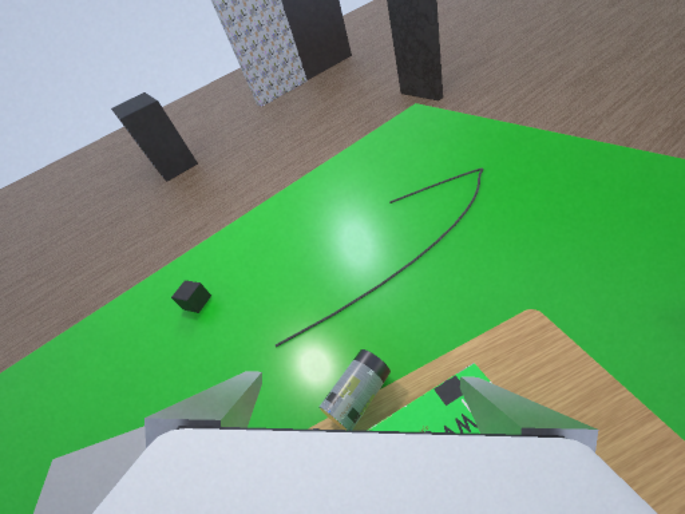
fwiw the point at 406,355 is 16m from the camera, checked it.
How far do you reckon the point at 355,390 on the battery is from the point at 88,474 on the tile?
Around 0.27m.
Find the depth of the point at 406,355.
I think there's been a mix-up: it looks like 0.327m, not 16m.
